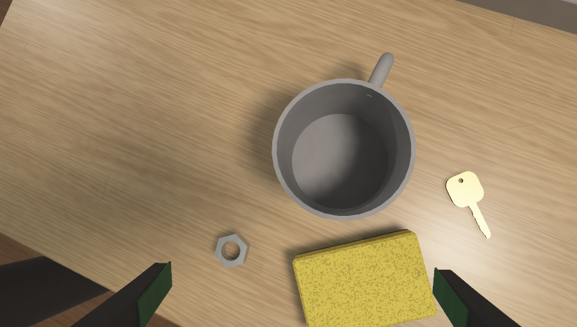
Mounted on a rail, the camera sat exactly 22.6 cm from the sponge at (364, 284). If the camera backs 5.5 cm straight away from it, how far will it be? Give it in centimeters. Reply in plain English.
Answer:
Going by the figure you gave, it's 28.1 cm.
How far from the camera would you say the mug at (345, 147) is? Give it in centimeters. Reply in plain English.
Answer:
It's 25.3 cm away.
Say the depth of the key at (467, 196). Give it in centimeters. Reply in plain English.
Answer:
24.2 cm.
